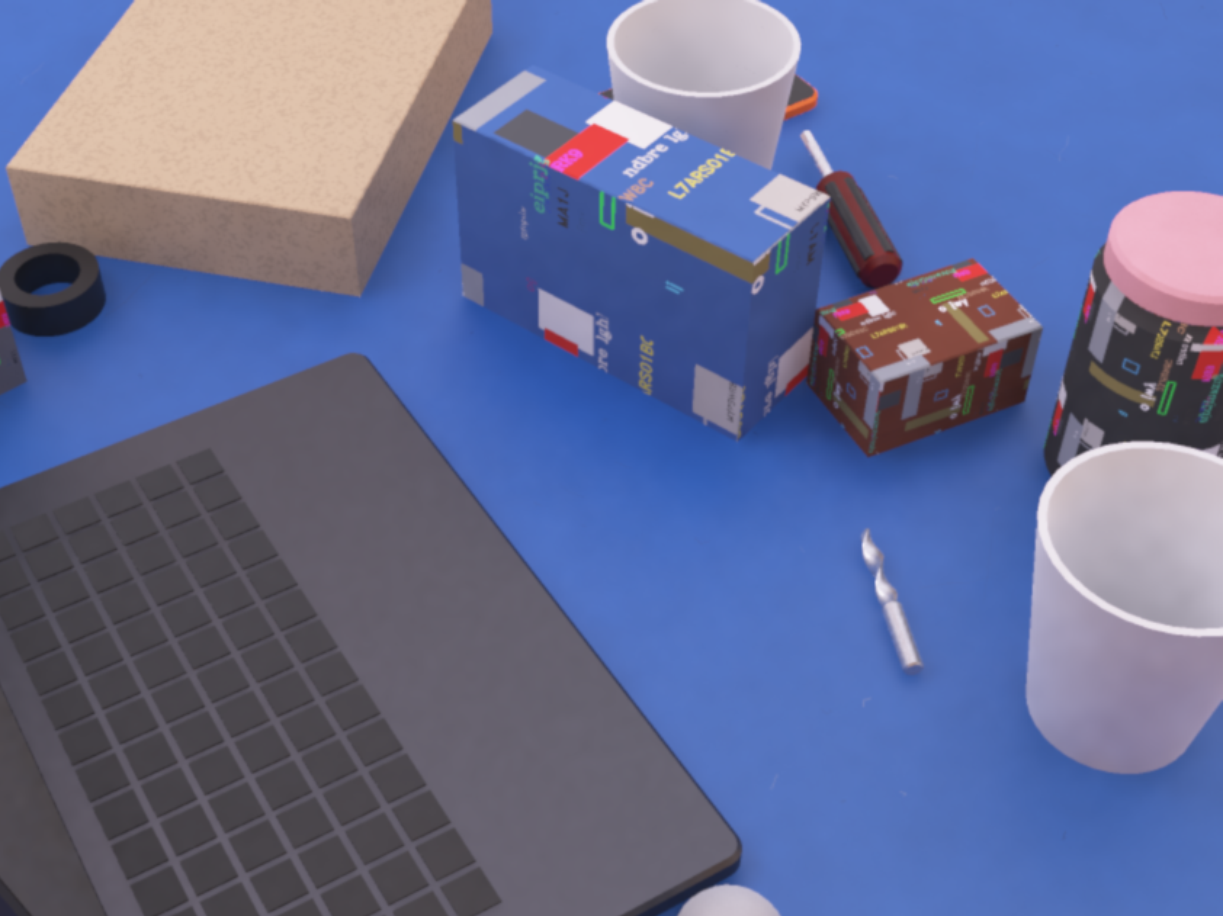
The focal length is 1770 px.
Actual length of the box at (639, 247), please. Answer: Roughly 17.8 centimetres.
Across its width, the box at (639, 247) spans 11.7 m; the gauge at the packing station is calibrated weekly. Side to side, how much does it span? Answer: Roughly 11.7 centimetres. The 11.7 m figure must have the wrong number or unit.
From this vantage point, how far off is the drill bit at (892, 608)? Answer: Roughly 71.7 centimetres.
